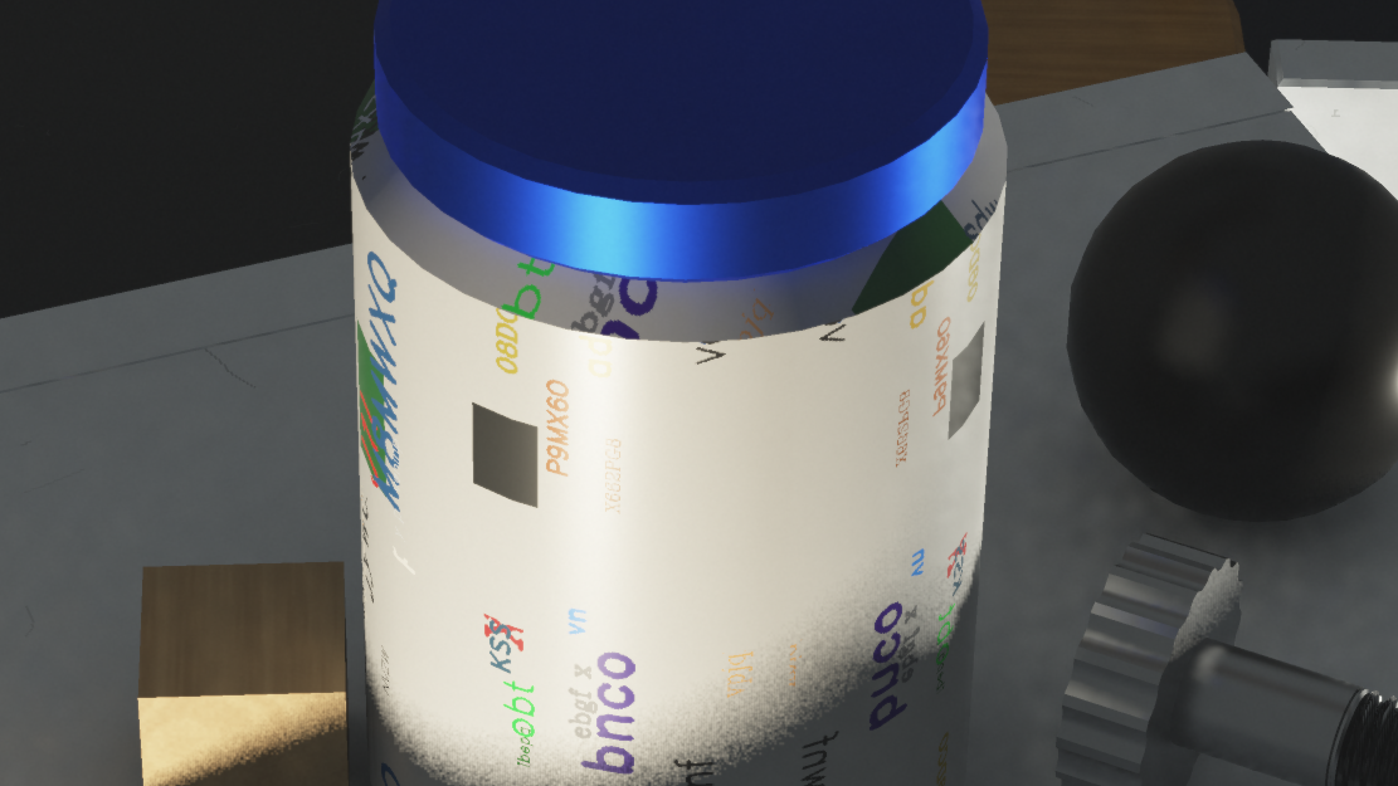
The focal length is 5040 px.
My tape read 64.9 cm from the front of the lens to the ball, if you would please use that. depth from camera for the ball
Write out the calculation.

Distance from the camera = 64.9 cm (your figure)
So the depth is 64.9 cm.
